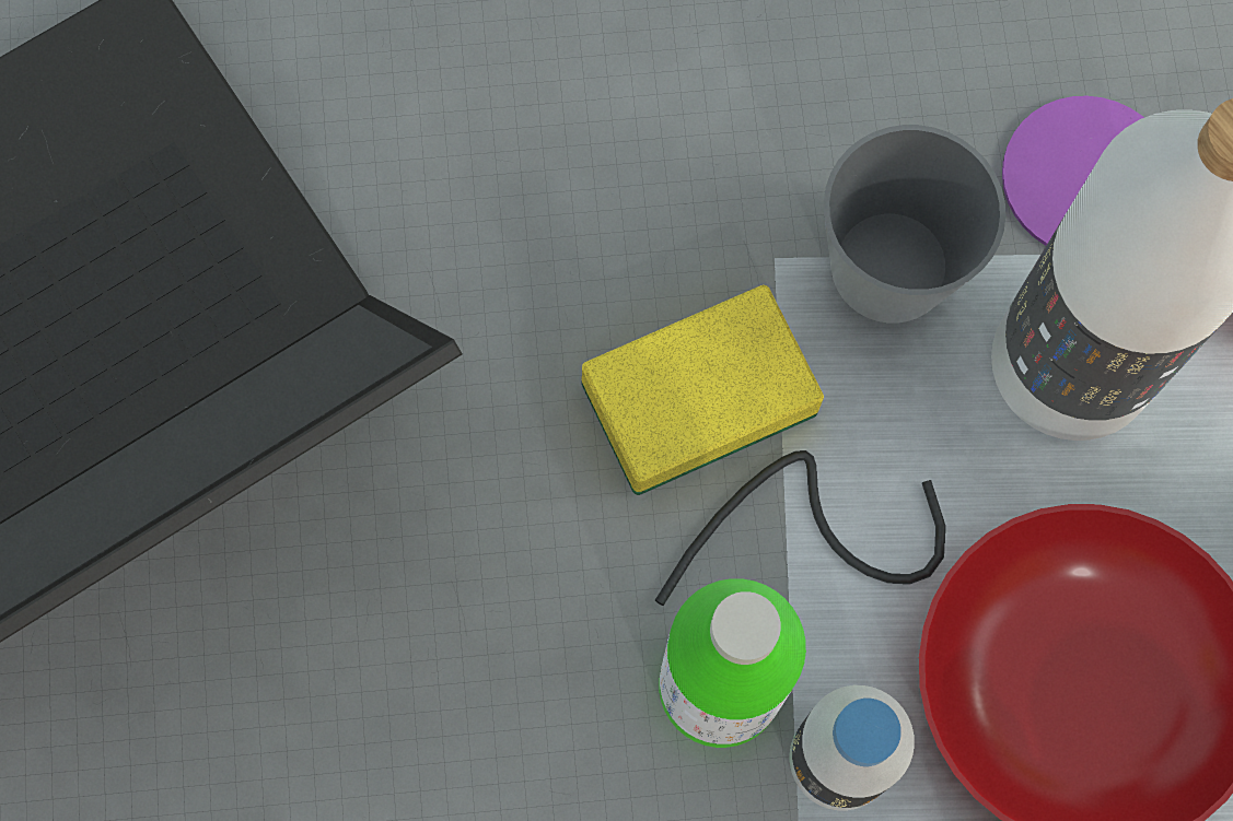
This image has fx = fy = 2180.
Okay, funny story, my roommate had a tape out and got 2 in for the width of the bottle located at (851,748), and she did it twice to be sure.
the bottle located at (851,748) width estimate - 2 in
